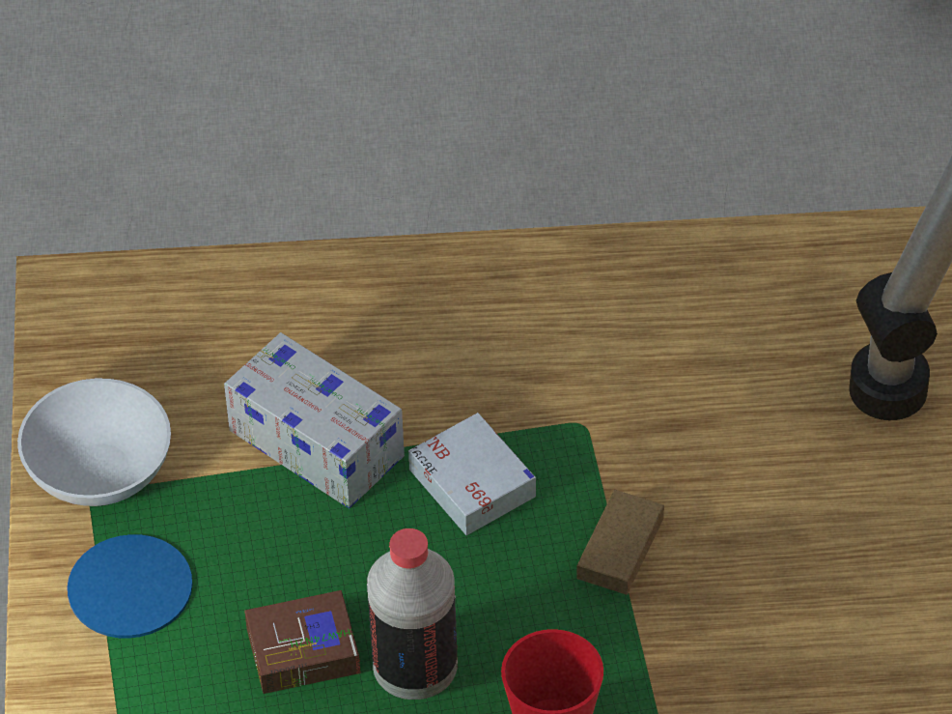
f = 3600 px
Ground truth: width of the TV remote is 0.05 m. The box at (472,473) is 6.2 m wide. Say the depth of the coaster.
3.02 m
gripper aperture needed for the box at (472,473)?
I think there's been a mix-up: it looks like 0.08 m, not 6.2 m.
